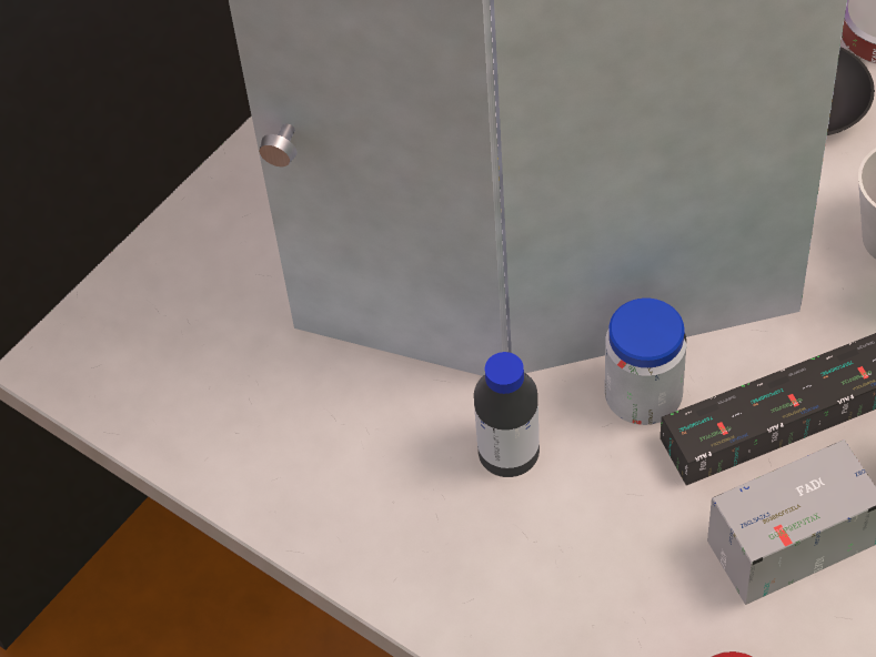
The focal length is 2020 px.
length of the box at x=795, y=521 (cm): 13
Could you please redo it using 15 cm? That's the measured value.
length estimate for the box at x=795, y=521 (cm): 15
